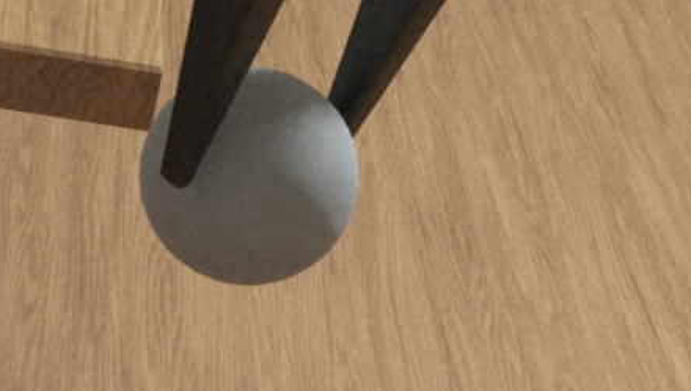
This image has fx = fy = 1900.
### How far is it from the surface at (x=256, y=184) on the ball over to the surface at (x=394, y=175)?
In the real scene, the surface at (x=256, y=184) on the ball and the surface at (x=394, y=175) are separated by 174.2 cm, point to point.

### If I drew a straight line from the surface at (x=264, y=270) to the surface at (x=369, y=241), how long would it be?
The segment joining the surface at (x=264, y=270) and the surface at (x=369, y=241) has a length of 159.4 cm.

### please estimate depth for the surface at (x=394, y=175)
The scene depth at the surface at (x=394, y=175) is 220.3 cm.

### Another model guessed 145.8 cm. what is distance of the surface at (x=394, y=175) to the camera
The surface at (x=394, y=175) is at a depth of 220.3 cm.

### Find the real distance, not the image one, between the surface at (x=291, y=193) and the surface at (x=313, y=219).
The Euclidean distance from the surface at (x=291, y=193) to the surface at (x=313, y=219) measures 1 cm.

